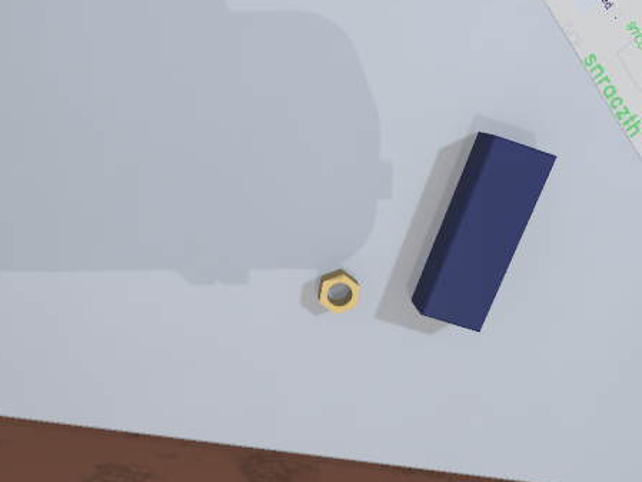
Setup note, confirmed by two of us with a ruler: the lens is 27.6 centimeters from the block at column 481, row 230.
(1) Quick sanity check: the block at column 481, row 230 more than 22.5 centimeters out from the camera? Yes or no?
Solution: yes
